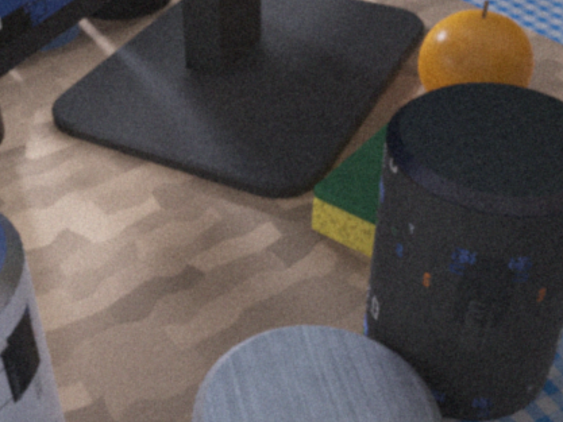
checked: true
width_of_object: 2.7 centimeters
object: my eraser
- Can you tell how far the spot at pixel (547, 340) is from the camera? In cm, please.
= 30.2
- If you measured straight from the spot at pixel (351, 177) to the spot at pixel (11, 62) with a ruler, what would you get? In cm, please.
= 17
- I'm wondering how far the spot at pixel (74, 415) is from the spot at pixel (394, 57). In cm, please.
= 30.4
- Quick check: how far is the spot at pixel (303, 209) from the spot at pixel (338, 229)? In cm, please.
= 3.1
